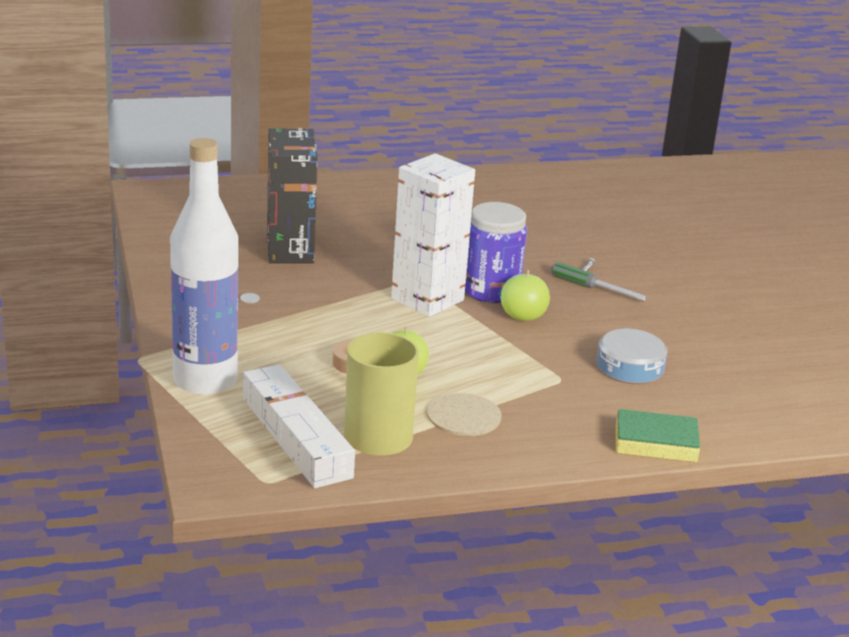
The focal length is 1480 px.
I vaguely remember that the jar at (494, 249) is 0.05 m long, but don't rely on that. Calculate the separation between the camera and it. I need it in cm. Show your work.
Real span ≈ 13.4 cm
Endpoints: (490, 303), (501, 202)
Apparent span = sqrt((501 - 490)^2 + (303 - 202)^2) = 102 px
Distance = focal length * real span / apparent span = 1480 * 13.4 / 102 = 194.4 cm
